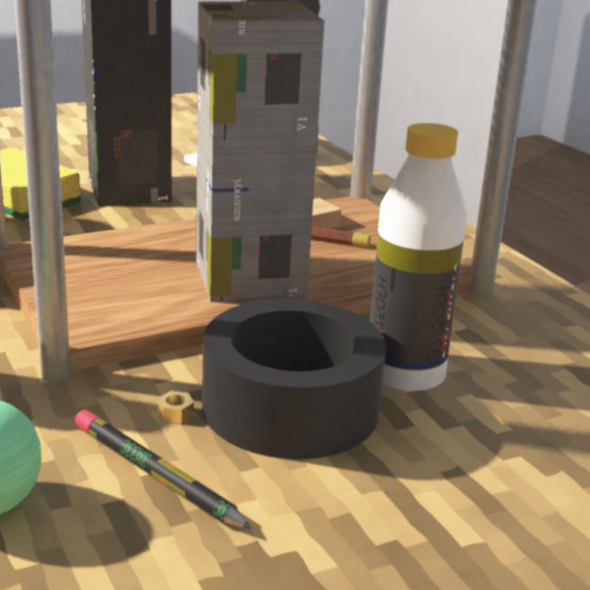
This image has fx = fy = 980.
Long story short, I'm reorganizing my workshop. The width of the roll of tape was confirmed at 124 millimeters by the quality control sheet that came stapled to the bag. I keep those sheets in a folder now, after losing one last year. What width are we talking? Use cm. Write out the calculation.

True size ≈ 12.4 cm (your figure)
Answer: 12.4 cm
